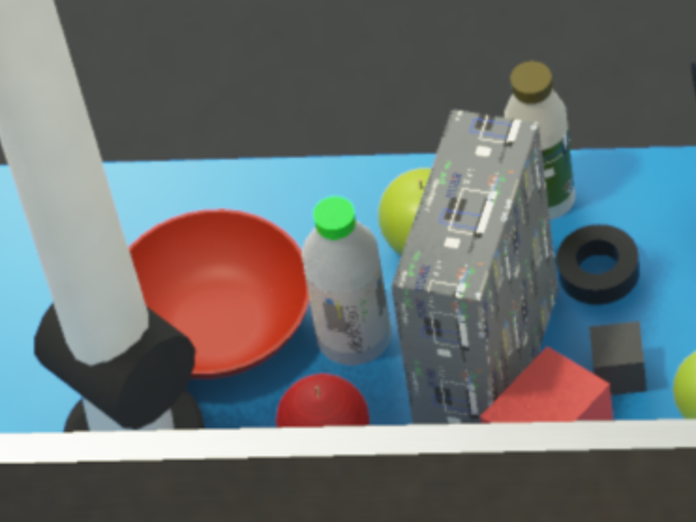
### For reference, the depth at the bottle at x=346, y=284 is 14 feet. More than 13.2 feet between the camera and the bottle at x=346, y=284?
yes

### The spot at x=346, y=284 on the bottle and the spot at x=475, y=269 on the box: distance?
approximately 0.6 feet

